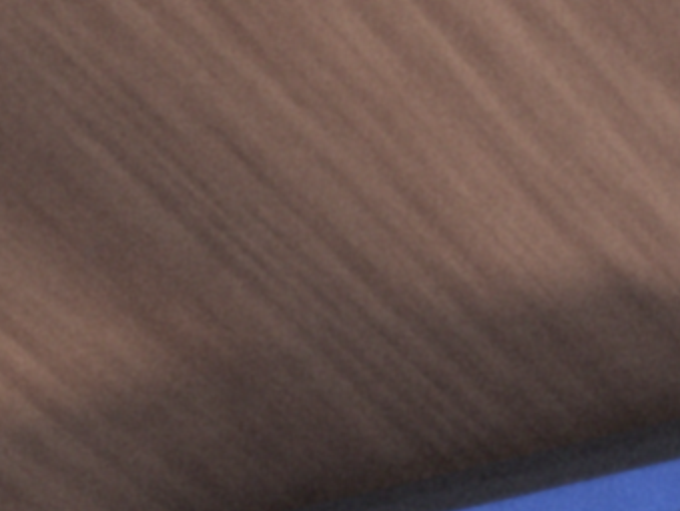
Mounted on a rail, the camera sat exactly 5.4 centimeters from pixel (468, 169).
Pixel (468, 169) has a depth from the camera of 5.4 centimeters.
